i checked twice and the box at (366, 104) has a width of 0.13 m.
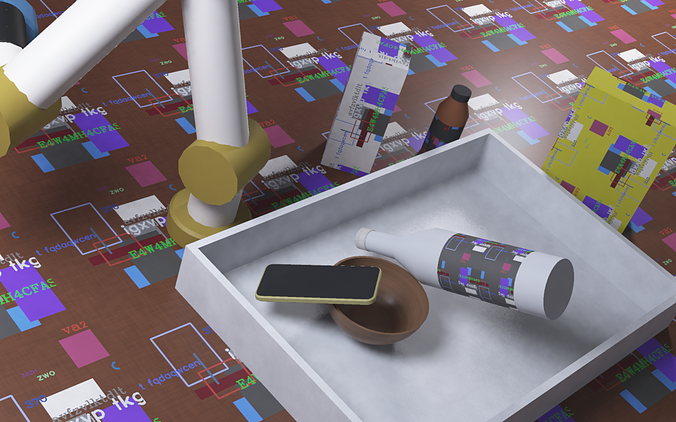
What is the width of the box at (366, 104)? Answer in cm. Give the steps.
Physical span ≈ 13.0 cm (from the question)
So the width is 13.0 cm.
